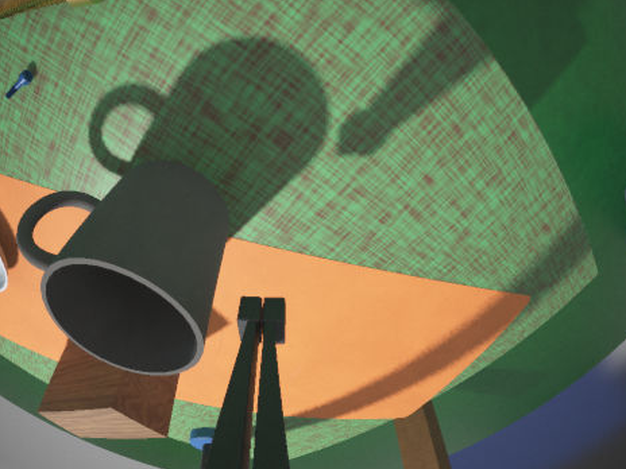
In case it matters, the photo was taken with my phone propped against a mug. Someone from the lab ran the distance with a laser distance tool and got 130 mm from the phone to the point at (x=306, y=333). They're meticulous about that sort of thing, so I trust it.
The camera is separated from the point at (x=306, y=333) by 130 mm.
